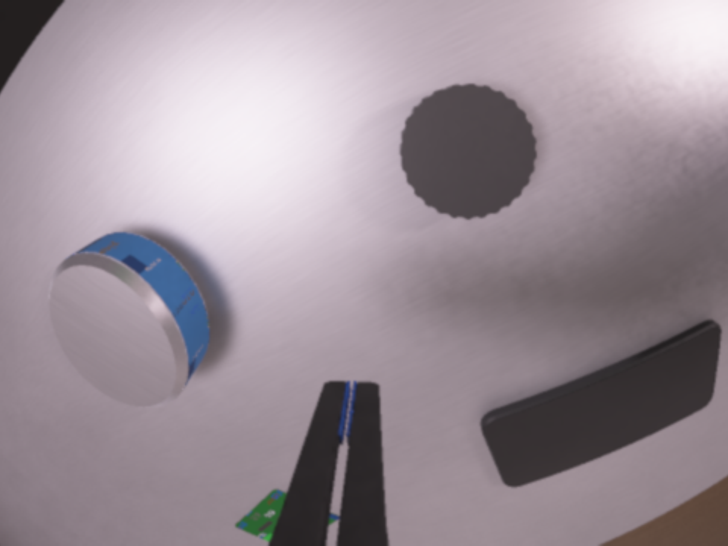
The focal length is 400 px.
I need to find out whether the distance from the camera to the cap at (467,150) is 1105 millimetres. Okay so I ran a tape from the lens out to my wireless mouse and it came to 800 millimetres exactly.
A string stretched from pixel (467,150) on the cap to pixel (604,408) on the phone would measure 165 millimetres.
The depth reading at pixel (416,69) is 136 millimetres.
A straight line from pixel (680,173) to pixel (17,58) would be 898 millimetres long.
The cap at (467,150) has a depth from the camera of 129 millimetres.
